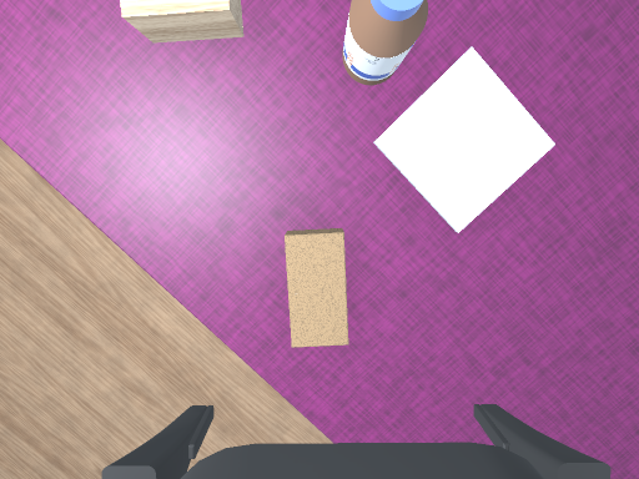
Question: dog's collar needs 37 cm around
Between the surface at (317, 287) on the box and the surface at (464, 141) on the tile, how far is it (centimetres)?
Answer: Looks like 17.2 cm.

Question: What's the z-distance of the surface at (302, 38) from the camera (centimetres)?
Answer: 30.7 cm.

